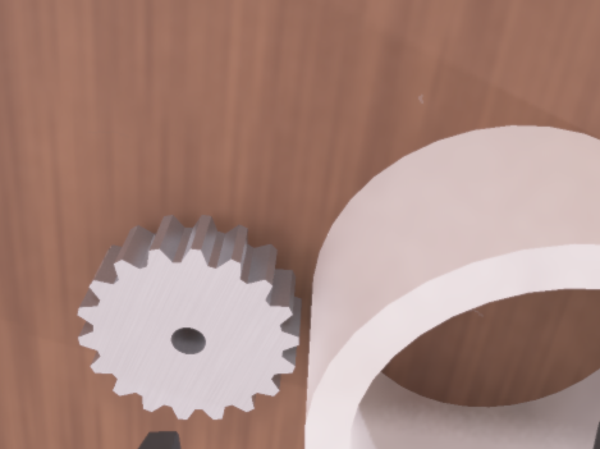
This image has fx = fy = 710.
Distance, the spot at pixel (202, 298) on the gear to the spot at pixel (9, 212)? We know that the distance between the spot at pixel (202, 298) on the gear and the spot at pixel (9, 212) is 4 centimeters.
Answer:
4 centimeters.
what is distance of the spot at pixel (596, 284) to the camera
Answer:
Approximately 8.9 centimeters.
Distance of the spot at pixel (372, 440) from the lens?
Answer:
Approximately 12.8 centimeters.
